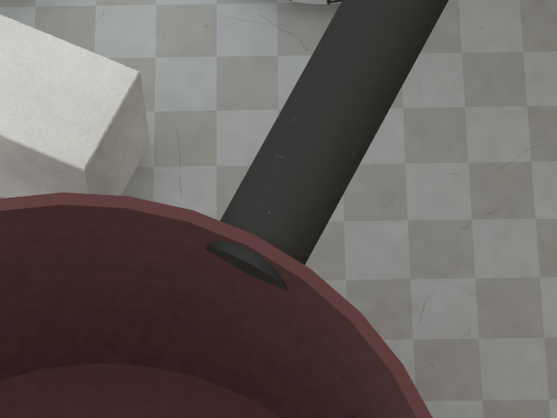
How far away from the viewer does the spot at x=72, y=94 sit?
About 52.1 cm.
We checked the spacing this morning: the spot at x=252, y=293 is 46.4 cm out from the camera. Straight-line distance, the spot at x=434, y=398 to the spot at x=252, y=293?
About 8.5 cm.
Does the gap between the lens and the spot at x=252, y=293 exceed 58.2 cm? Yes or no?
No.
